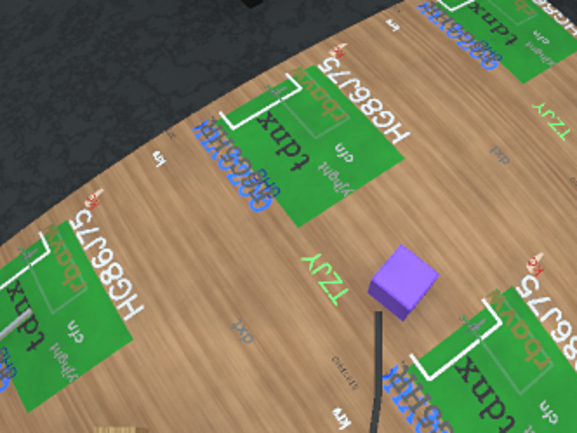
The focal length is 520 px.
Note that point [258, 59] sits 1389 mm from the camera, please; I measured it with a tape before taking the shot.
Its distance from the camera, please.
The depth of point [258, 59] is 1389 mm.

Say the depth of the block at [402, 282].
The camera is separated from the block at [402, 282] by 372 mm.

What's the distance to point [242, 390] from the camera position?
The z-distance from the camera to point [242, 390] is 381 mm.

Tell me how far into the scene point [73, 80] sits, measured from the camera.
In camera coordinates, point [73, 80] has a depth of 1416 mm.

